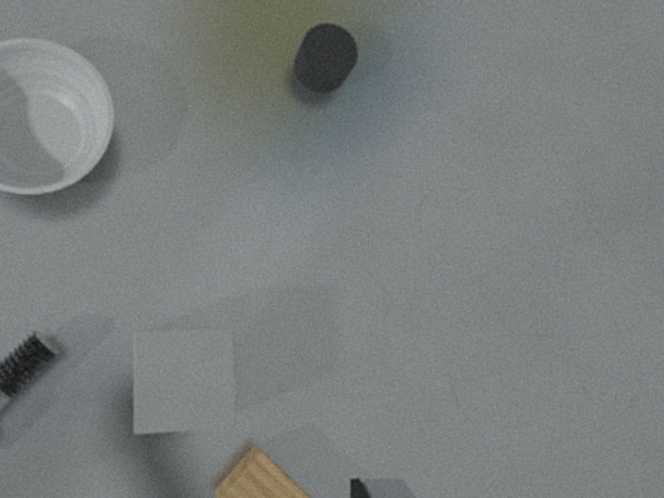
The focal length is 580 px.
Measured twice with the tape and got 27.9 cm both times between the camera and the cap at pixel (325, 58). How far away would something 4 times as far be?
It works out to 111.6 cm.
